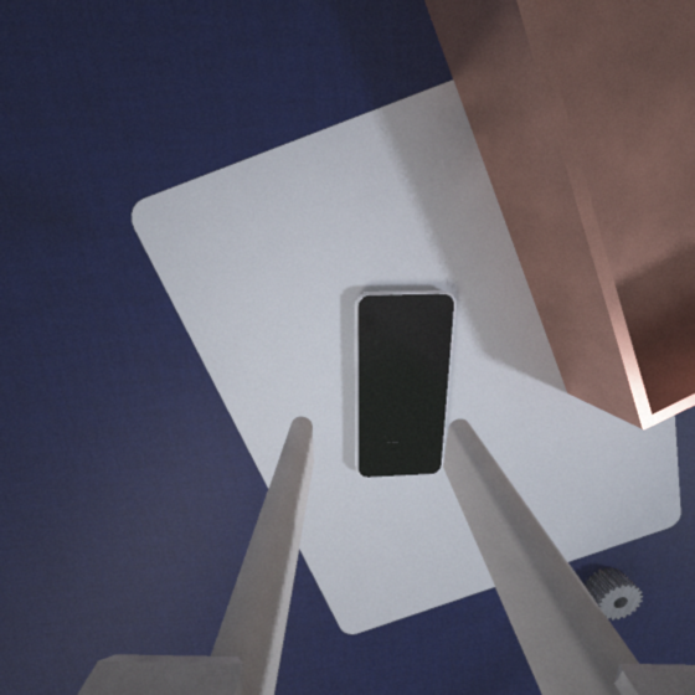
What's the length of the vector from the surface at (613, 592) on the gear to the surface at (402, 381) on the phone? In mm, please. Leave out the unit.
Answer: 296
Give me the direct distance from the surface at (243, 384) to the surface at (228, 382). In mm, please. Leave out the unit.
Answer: 11
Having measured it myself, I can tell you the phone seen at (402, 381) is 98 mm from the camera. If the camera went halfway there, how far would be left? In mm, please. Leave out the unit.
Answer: 49
